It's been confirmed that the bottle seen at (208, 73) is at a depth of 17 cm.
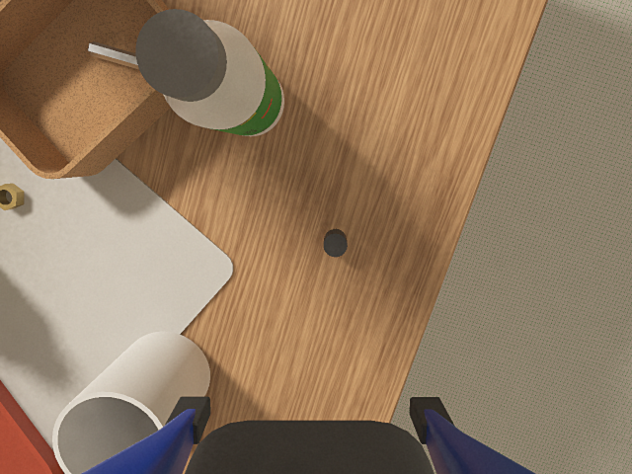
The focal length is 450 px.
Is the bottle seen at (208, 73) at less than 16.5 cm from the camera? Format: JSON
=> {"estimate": false}
